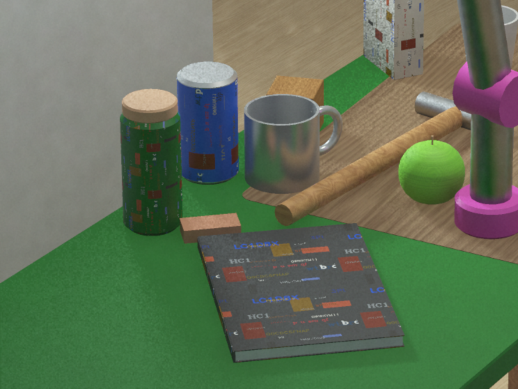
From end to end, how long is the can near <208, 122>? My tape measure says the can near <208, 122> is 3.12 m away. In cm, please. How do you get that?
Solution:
Depth = 312.0 cm, as given
Endpoints: (206, 62), (208, 184)
Span in pixels = √((208 − 206)² + (184 − 62)²) = 122 px
Focal length ≈ 2850 px
True span = depth × span in pixels ÷ focal length = 312.0 × 122 ÷ 2850 = 13.4 cm
